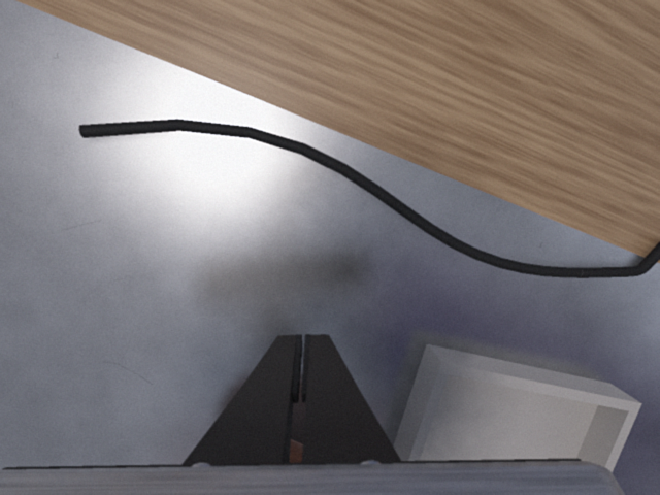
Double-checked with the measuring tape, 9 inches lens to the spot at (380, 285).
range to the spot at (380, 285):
9 inches
